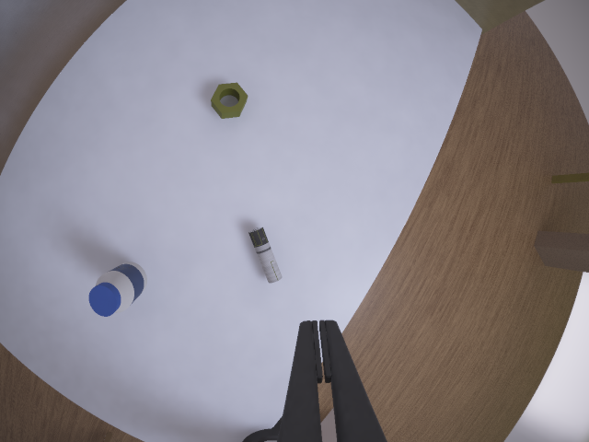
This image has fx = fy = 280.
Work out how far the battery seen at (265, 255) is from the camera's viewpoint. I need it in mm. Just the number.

314

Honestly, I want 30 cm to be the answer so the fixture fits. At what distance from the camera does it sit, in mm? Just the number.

314

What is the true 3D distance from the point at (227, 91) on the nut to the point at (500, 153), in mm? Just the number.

2253

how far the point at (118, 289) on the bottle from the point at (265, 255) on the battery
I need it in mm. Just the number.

166

